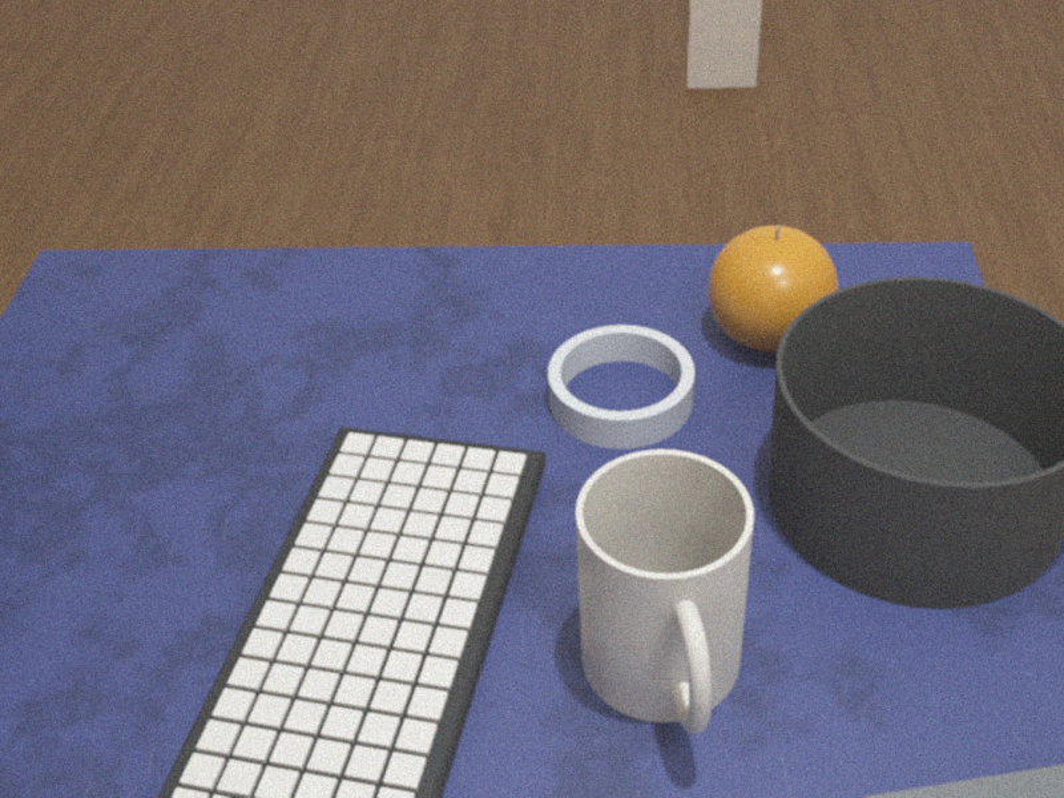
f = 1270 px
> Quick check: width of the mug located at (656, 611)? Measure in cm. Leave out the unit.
7.8
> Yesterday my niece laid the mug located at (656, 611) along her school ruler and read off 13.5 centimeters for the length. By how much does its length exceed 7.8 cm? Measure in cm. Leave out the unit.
5.7
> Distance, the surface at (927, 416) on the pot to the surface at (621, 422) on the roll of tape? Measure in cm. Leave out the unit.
19
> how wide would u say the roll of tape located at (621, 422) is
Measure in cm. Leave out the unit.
8.8
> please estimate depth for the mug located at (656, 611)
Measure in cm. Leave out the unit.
57.6
